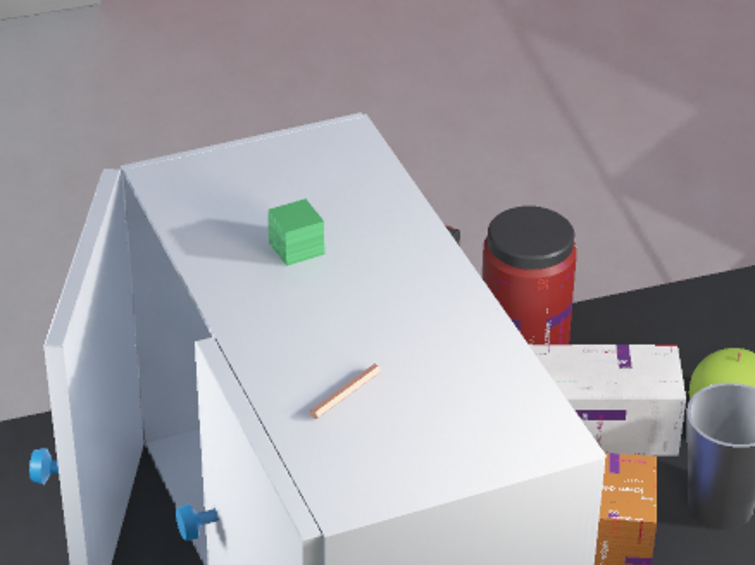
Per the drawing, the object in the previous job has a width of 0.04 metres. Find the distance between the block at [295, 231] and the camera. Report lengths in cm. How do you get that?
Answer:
Physical size ~ 4.2 cm
Edges: (270, 239), (323, 224)
Size in pixels = sqrt((323 - 270)**2 + (239 - 224)**2) = 55 px
Focal length ~ 2250 px
Depth = focal length * physical size / size in pixels = 2250 * 4.2 / 55 = 171.8 cm
